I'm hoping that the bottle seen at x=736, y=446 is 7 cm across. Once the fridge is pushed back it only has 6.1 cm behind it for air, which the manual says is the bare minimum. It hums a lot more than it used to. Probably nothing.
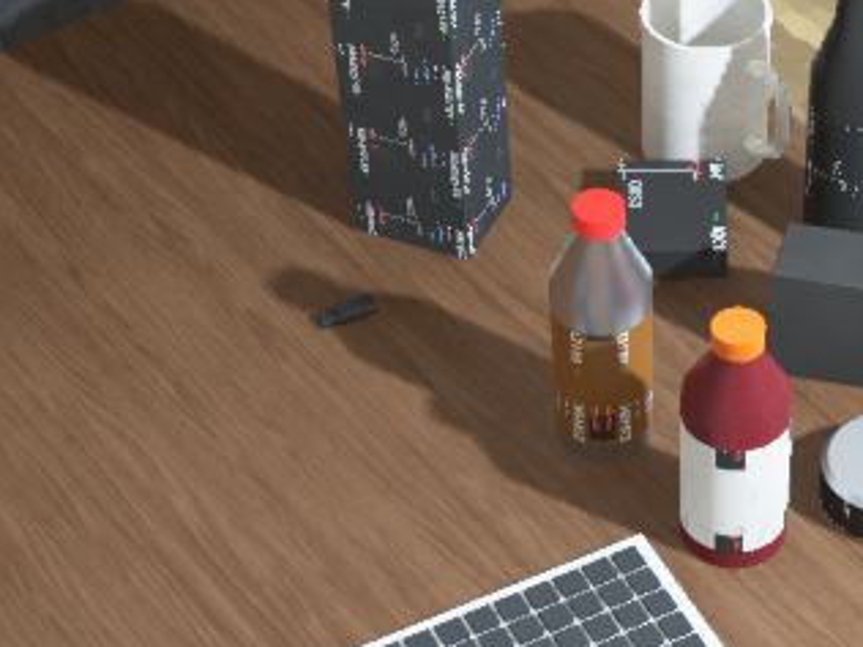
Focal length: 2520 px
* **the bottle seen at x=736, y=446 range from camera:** 141 cm
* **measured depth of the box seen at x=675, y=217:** 166 cm
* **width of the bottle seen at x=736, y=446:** 6 cm
